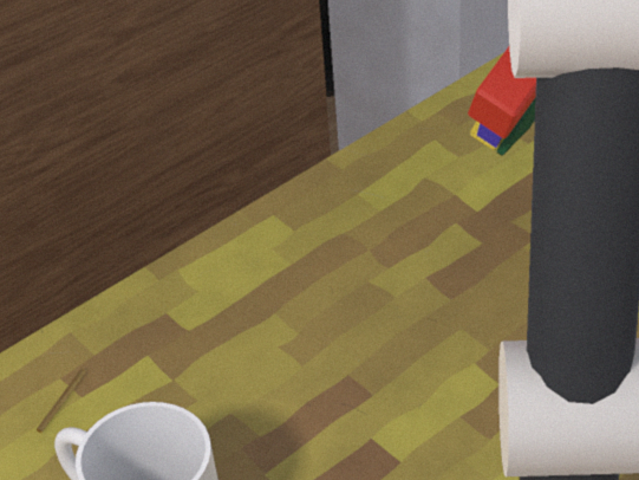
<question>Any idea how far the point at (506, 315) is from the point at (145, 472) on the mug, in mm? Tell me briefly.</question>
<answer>roughly 298 mm</answer>
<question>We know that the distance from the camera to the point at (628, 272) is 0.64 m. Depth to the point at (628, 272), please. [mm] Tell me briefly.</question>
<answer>According to the information above, 640 mm.</answer>
